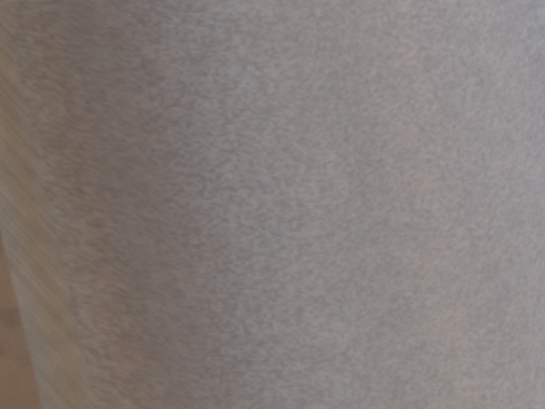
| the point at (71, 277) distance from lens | 67.7 cm |
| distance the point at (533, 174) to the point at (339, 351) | 3.2 cm |
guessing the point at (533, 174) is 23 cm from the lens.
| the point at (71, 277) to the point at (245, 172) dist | 3.7 cm |
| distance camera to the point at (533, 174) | 66.6 cm |
